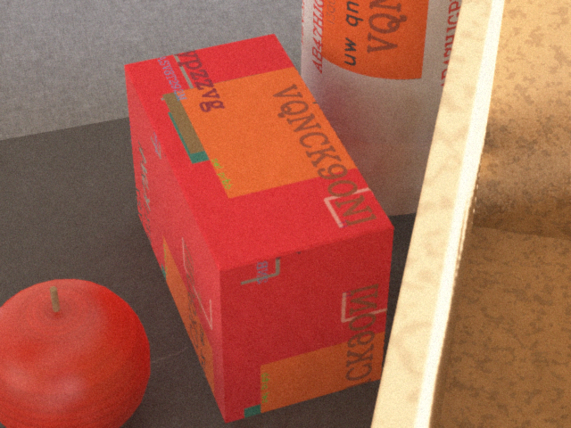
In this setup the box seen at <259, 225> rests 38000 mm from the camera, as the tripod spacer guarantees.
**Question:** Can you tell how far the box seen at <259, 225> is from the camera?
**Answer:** That 38000 mm doesn't fit this picture. I'd estimate 448 mm.

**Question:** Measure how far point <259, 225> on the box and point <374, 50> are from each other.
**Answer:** 103 mm

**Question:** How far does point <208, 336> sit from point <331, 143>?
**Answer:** 83 mm

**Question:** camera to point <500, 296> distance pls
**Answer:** 532 mm

